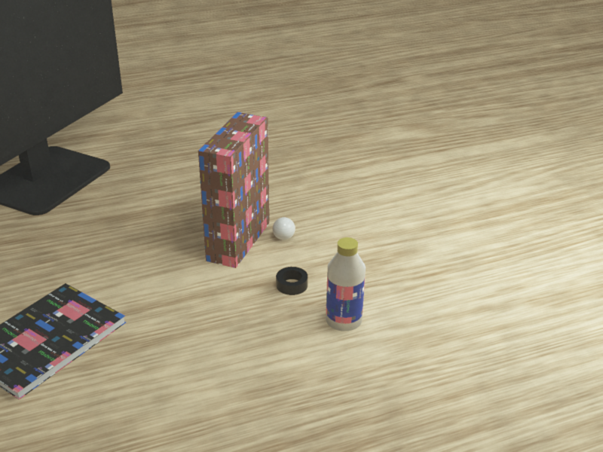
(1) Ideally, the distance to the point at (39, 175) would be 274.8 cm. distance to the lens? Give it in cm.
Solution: 157.3 cm
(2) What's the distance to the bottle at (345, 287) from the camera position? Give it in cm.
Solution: 117.5 cm
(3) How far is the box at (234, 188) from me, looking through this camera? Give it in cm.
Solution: 127.3 cm
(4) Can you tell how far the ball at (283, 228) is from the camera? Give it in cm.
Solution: 139.7 cm
